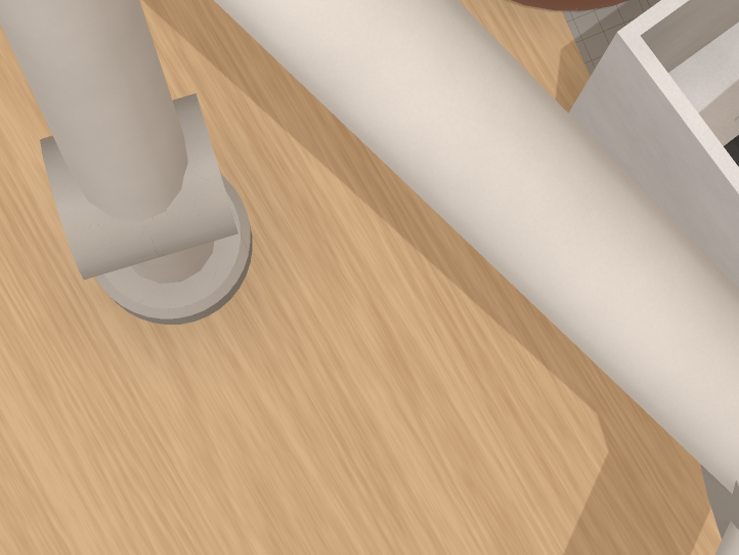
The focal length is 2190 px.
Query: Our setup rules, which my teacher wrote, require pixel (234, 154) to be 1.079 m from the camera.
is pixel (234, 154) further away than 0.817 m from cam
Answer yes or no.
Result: yes
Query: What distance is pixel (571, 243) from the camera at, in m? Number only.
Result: 0.537
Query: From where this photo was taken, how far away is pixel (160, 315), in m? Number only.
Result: 0.923
